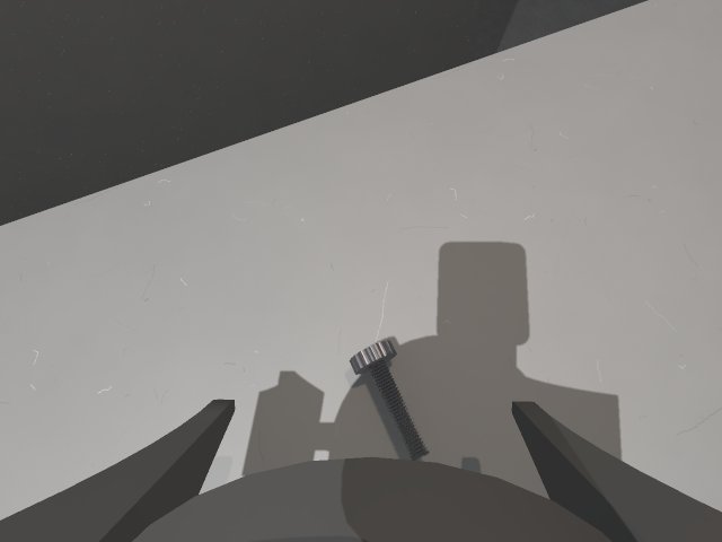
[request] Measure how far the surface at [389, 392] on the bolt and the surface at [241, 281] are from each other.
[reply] About 88 millimeters.
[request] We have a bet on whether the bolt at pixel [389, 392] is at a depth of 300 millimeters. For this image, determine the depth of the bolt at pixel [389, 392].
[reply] About 159 millimeters.
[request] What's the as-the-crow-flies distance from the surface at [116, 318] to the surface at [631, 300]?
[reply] About 236 millimeters.
